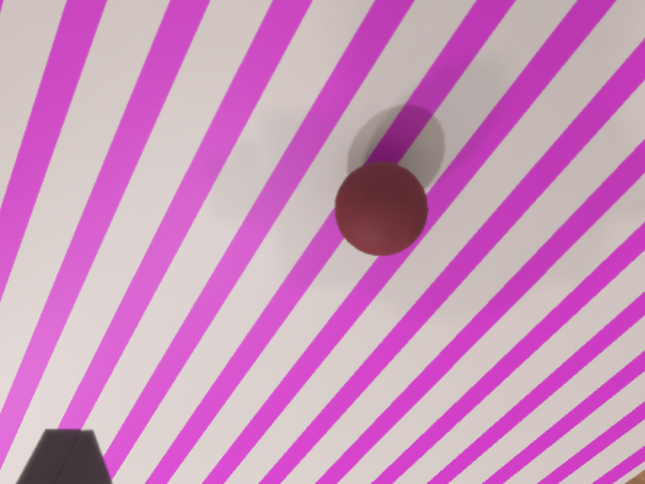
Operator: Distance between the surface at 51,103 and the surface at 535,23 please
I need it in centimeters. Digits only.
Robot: 16.7
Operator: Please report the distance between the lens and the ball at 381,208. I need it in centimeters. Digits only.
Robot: 21.7
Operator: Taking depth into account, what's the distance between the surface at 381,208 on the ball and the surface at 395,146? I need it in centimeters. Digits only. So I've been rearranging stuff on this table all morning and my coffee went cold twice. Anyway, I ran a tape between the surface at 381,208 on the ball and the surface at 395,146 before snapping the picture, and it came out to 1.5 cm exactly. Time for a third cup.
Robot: 1.5
